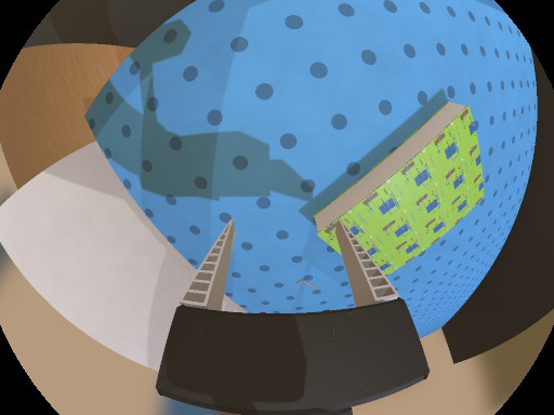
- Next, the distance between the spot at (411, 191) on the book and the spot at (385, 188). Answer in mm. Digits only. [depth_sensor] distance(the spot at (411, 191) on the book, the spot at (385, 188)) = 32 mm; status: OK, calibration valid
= 32
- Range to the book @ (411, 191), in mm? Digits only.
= 144
